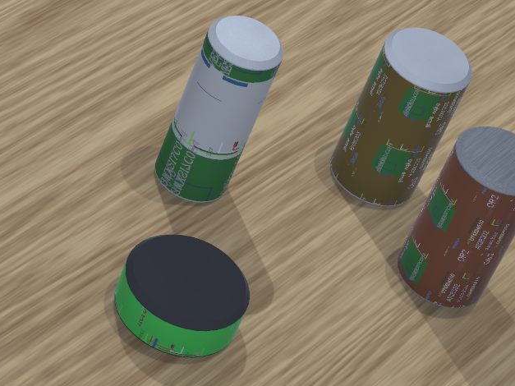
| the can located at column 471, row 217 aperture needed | 0.06 m |
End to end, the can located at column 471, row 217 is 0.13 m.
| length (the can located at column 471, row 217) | 0.13 m |
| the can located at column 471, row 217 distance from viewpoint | 1.53 m |
